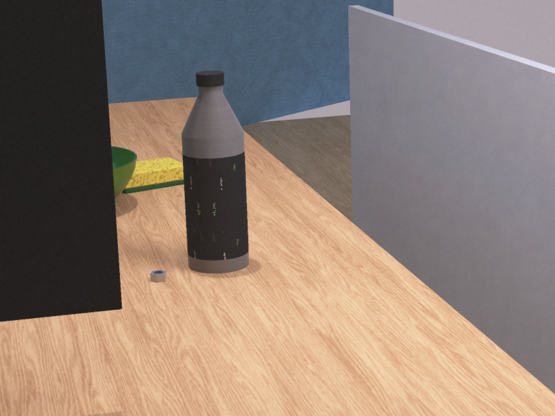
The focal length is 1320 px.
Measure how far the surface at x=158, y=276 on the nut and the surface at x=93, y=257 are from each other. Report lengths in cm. 34
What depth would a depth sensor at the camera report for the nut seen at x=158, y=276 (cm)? 141.2
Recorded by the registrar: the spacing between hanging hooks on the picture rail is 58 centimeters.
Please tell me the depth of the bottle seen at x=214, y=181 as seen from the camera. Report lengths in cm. 141
